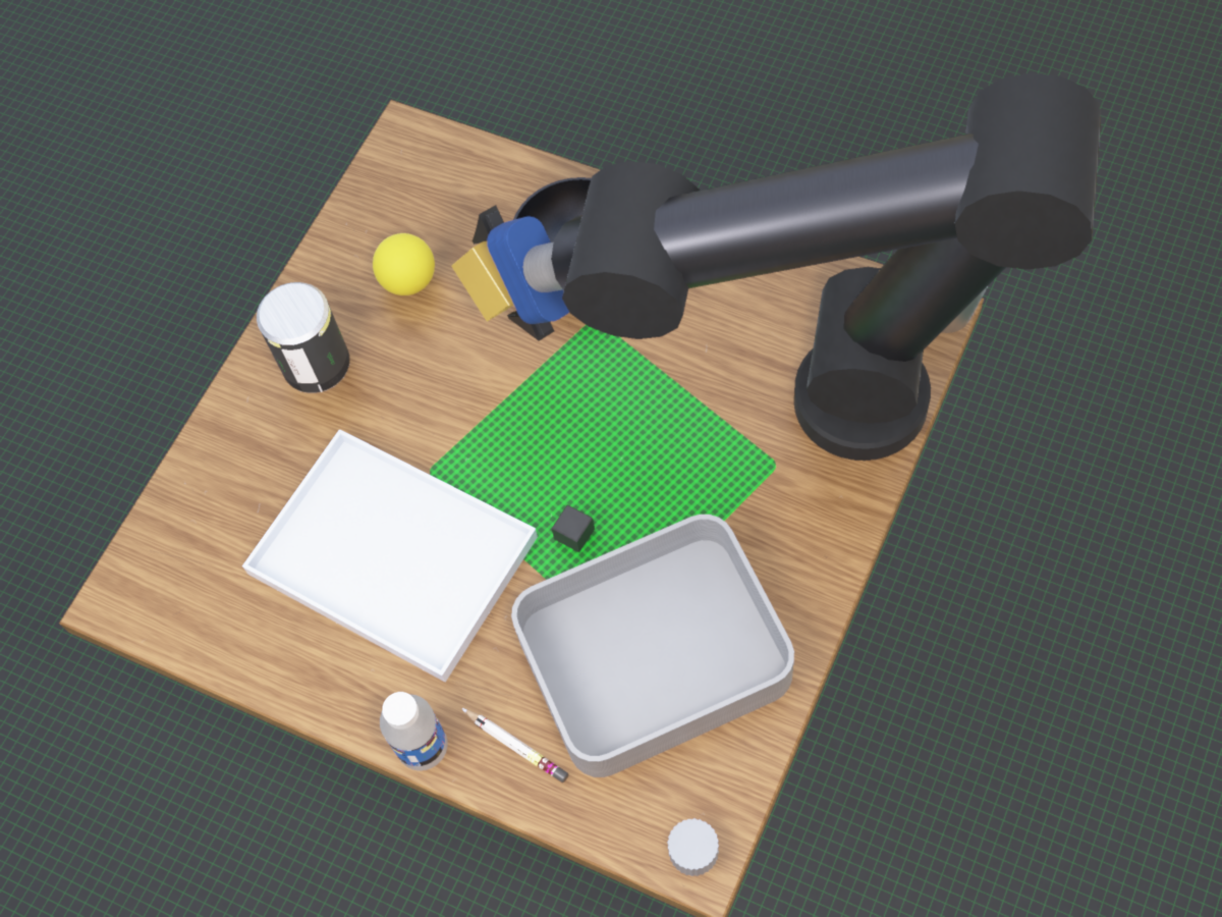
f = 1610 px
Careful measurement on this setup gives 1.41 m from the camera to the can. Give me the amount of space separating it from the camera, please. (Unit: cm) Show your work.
Depth = 141.0 cm (from the question)
No estimate is needed, so the answer is 141.0 cm.
